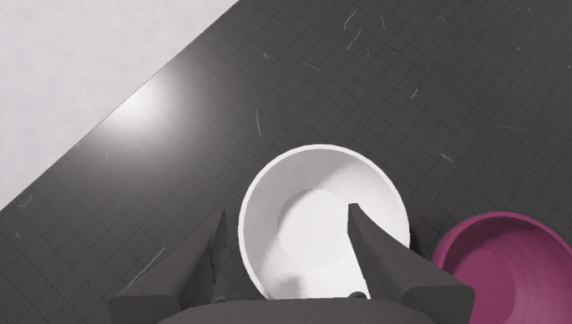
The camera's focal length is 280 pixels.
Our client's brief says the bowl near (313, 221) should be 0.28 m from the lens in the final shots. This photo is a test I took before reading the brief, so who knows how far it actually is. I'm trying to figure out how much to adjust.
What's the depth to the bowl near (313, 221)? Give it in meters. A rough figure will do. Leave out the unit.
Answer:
0.22
